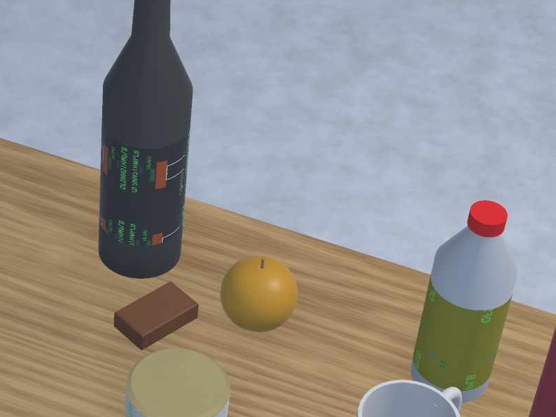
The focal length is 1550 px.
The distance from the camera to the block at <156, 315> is 4.4 ft.
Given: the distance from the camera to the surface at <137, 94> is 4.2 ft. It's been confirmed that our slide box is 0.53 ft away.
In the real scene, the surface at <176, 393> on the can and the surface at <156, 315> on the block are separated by 0.4 ft, point to point.
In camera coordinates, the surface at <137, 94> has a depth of 4.2 ft.
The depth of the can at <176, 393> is 4.1 ft.
